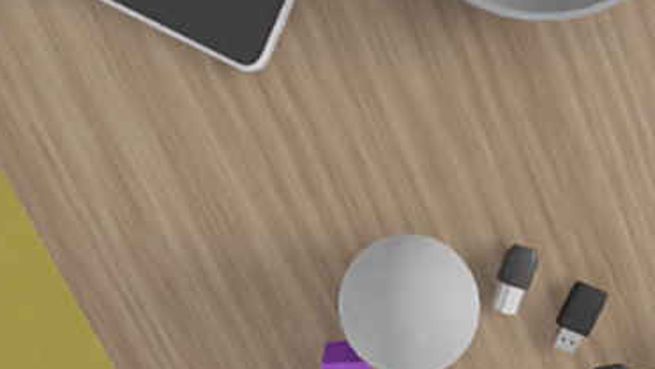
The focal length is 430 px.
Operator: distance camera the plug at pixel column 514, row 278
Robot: 8.4 inches
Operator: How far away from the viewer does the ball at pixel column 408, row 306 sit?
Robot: 6.7 inches
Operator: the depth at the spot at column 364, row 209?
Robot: 9.1 inches
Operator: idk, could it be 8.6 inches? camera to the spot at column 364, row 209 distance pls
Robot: 9.1 inches
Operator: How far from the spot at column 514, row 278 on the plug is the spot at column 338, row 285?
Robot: 3.7 inches
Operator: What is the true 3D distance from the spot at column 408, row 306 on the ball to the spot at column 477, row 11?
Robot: 5.9 inches
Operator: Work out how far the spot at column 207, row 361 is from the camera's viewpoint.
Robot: 9.9 inches
